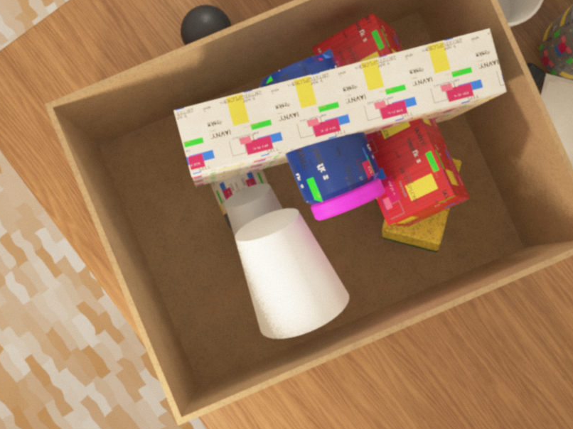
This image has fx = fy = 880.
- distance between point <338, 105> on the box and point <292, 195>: 24 cm
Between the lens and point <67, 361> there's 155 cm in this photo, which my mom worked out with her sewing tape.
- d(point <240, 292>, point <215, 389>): 14 cm
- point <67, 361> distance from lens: 155 cm
